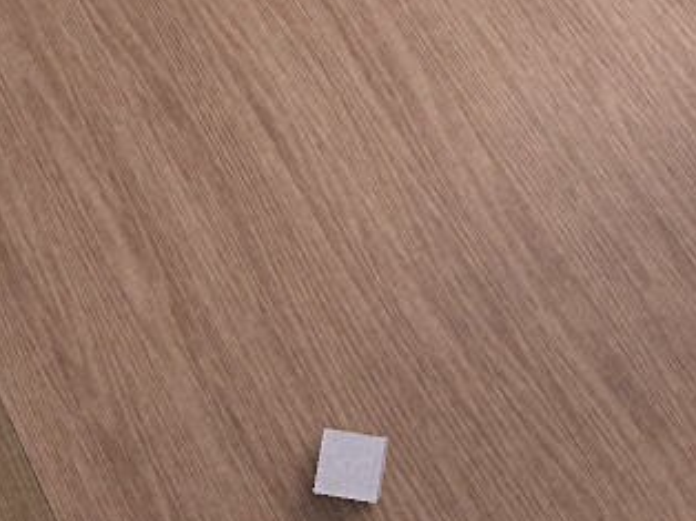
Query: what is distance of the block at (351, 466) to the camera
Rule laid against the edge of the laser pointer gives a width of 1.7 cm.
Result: about 34 cm
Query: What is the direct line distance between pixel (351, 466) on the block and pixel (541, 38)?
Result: about 28 cm
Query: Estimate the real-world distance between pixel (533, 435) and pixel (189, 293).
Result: about 21 cm
